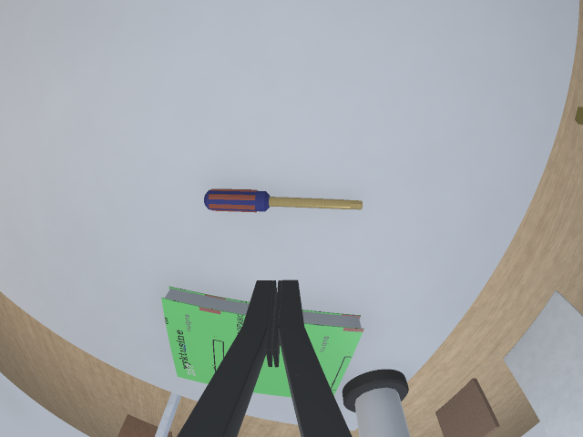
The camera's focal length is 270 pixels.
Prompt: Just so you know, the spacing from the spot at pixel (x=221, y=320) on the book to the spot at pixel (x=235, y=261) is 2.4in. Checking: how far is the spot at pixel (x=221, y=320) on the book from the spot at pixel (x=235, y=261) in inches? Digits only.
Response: 2.4

